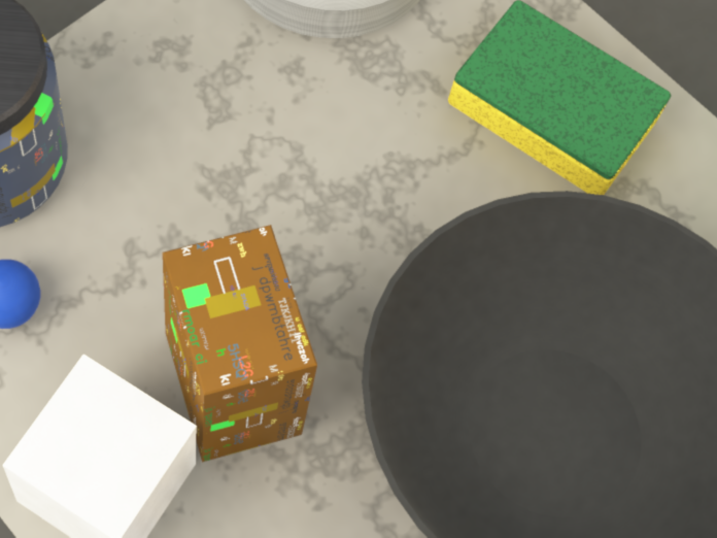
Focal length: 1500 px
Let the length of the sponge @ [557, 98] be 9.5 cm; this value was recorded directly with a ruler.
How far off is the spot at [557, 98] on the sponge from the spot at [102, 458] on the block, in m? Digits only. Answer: 0.297
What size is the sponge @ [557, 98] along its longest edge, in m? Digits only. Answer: 0.095
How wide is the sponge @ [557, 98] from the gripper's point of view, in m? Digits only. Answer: 0.065
